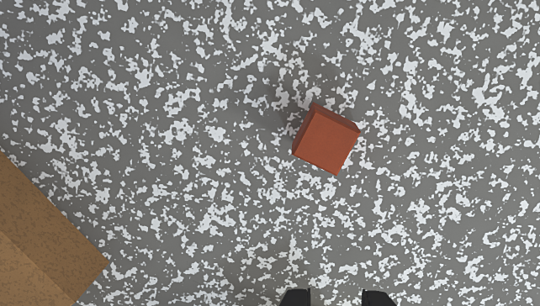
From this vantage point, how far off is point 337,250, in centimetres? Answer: 30.8 cm, roughly.
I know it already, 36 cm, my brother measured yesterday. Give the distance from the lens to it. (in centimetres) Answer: 36 cm from the camera.
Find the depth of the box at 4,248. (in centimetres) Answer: The camera is 31.1 cm from the box at 4,248.
